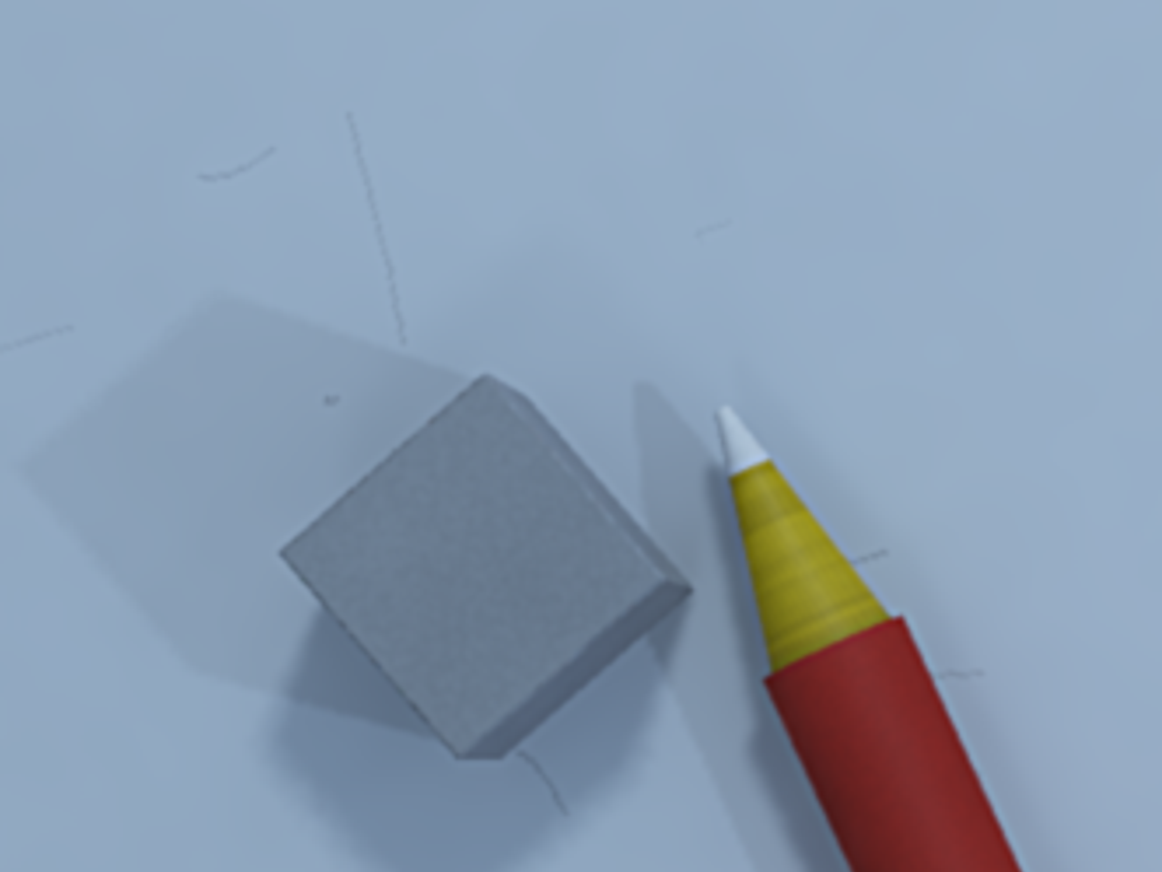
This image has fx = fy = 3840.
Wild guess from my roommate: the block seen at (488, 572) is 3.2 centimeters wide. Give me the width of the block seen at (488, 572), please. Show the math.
Depth: about 32.5 cm
Endpoints: (379, 664), (593, 478)
Apparent span = sqrt((593 - 379)^2 + (664 - 478)^2) = 284 px
Actual span = depth * apparent span / focal length = 32.5 * 284 / 3840 = 2.4 cm
